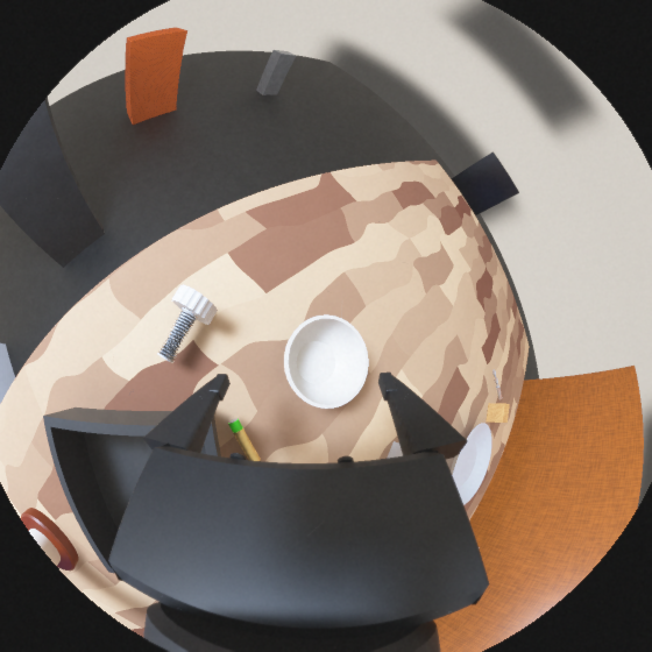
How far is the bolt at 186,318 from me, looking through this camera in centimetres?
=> 15.3 cm.
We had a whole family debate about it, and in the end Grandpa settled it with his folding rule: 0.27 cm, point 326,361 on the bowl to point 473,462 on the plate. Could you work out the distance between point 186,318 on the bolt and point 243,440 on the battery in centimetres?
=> roughly 11.3 cm
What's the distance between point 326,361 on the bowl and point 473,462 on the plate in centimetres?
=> It looks closer to 40.2 cm, so I'd double-check that 0.27 cm.
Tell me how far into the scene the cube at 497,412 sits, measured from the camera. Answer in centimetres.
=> Close to 35.6 cm.
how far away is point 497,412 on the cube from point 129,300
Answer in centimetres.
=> Straight line: 61.9 cm.
